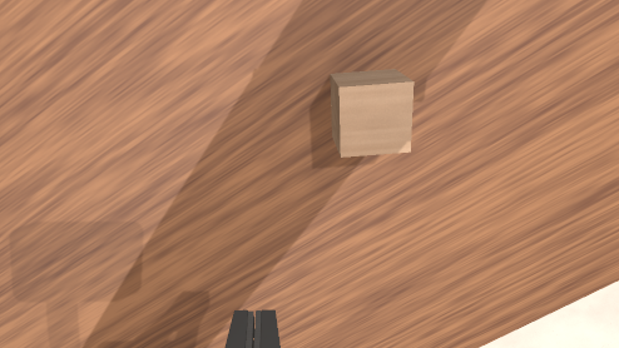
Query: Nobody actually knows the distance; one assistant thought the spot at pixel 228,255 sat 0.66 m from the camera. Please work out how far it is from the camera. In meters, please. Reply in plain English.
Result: It's roughly 0.3 m from the lens.
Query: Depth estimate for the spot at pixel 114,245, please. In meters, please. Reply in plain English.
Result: 0.291 m, roughly.
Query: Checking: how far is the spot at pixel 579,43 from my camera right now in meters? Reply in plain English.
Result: Depth: 0.265 m.
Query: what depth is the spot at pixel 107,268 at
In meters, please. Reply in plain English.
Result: 0.297 m, roughly.
